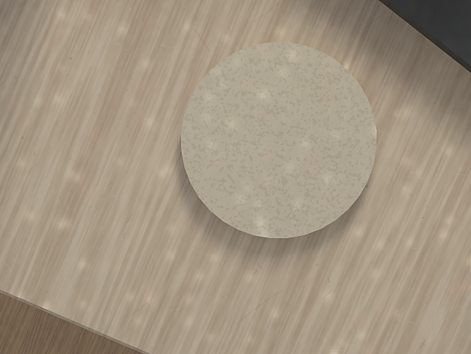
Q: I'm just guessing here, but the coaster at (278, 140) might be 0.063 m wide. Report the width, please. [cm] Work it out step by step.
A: Depth ≈ 42.5 cm
Edges: (181, 140), (376, 140)
Size in the image = 376 - 181 = 195 px
Focal length ≈ 860 px
True size = depth · size in the image / focal length = 42.5 · 195 / 860 = 9.6 cm
